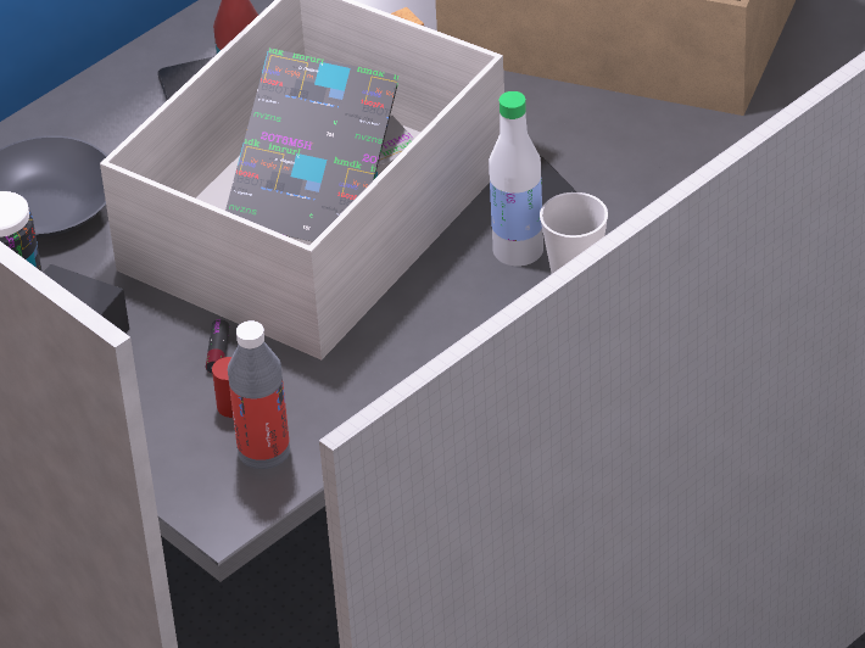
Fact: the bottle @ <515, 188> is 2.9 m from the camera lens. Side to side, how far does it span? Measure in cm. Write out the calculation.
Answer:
Distance = 290.0 cm (from the question)
Edges: (490, 179), (540, 177)
Span in the image = √((540 − 490)² + (179 − 177)²) = 50 px
Focal length ≈ 3210 px
Real span = distance × span in the image / focal length = 290.0 × 50 / 3210 = 4.5 cm
